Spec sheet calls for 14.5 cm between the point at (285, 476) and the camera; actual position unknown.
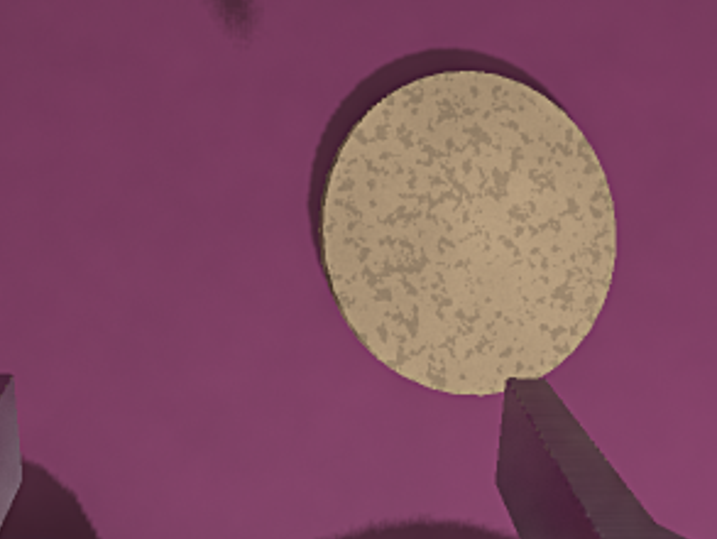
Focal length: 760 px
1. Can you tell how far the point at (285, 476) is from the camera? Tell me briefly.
Somewhere near 20.5 cm.
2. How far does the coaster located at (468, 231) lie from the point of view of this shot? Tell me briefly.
It's 21.6 cm away.
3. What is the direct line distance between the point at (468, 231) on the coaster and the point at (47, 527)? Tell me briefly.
Somewhere around 13.2 cm.
